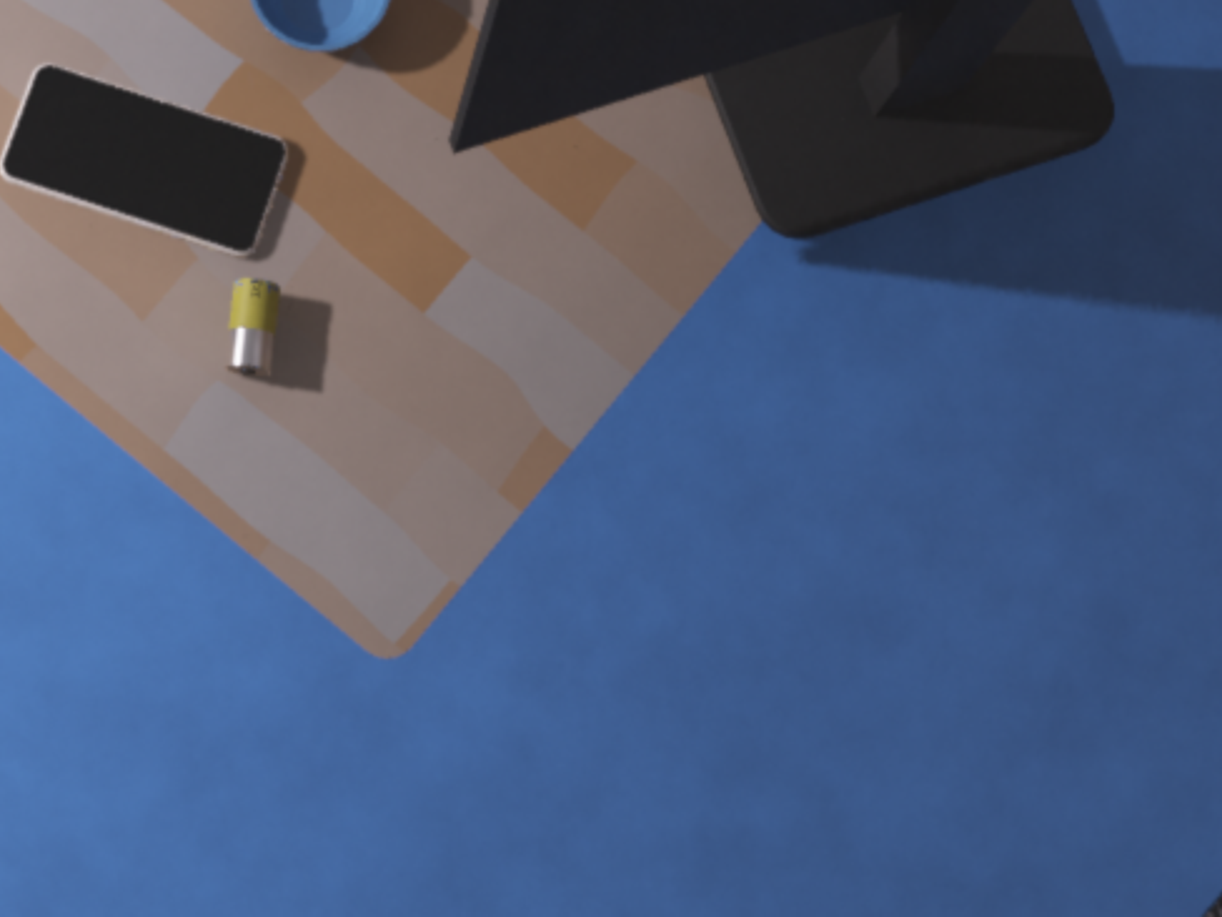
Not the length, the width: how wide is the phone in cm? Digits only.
7
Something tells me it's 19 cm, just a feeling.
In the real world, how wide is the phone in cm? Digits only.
7
